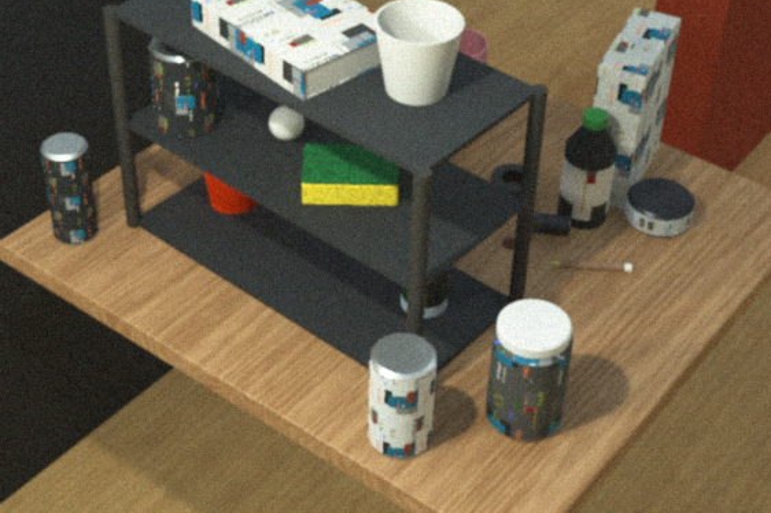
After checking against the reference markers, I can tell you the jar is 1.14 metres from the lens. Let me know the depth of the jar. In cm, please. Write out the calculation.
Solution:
Distance: about 114.0 cm (given)
So the depth is 114.0 cm.
